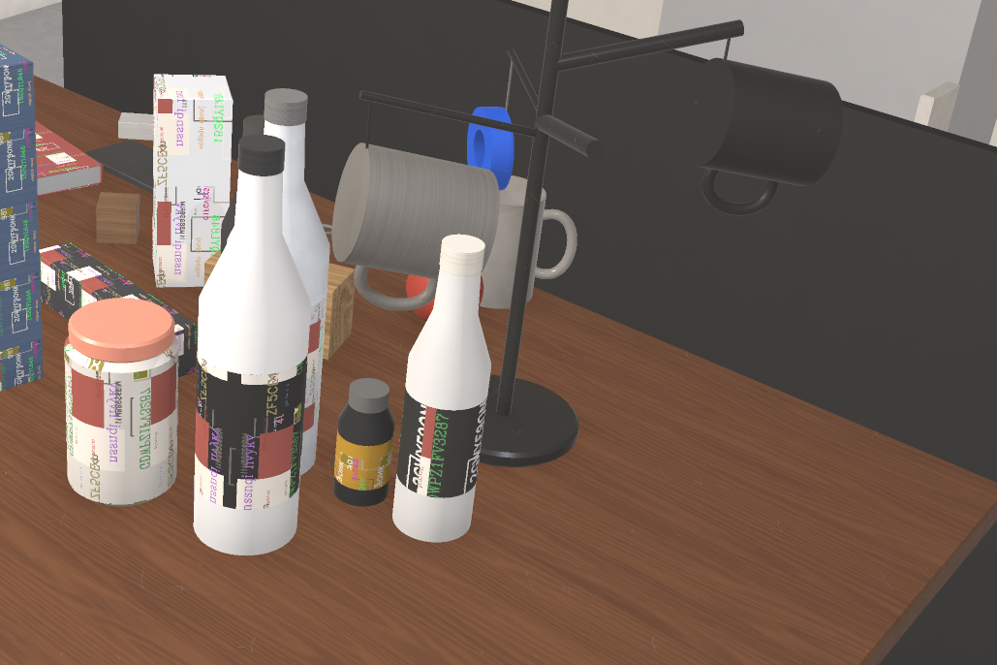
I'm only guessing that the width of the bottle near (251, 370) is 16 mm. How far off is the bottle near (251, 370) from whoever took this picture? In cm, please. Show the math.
Actual span ~ 7.3 cm
Edge pixels: (198, 343), (308, 346)
Span in the image = sqrt((308 - 198)**2 + (346 - 343)**2) = 110 px
Focal length ~ 1450 px
Depth = focal length * actual span / span in the image = 1450 * 7.3 / 110 = 96.2 cm
